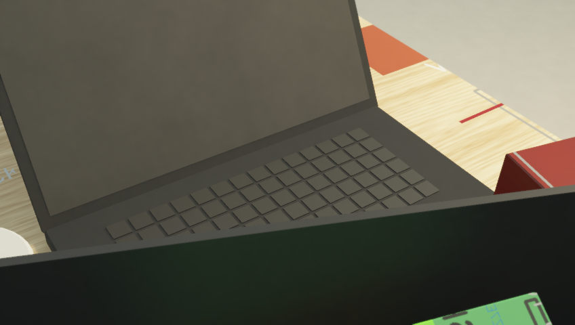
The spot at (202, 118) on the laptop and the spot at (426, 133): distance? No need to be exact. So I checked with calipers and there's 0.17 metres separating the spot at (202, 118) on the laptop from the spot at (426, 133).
0.17 metres
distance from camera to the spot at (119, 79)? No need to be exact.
Approximately 0.41 metres
